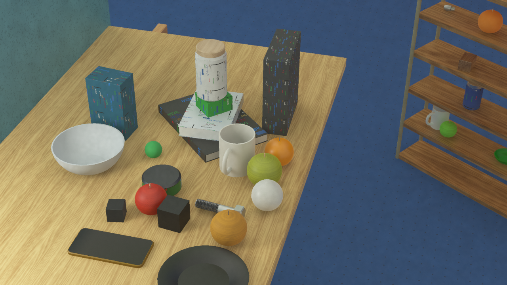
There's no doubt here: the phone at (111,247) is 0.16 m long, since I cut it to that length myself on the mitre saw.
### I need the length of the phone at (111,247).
0.16 m

